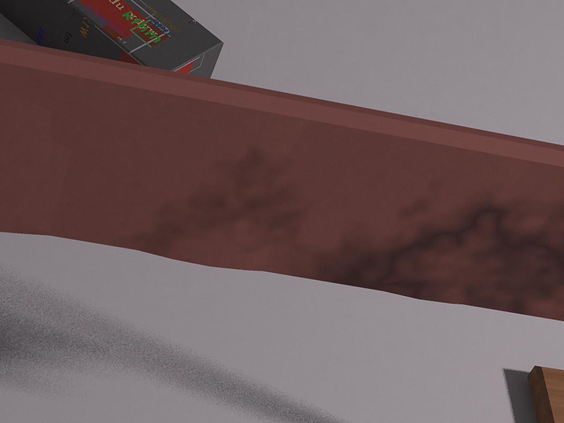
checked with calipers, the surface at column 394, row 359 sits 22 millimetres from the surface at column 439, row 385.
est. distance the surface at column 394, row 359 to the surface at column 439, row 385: 22 millimetres
